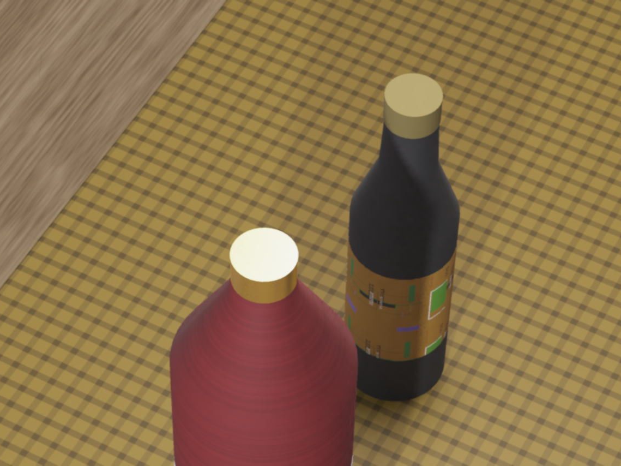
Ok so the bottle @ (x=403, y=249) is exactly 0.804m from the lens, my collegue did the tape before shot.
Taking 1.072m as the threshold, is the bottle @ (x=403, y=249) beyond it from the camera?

nope

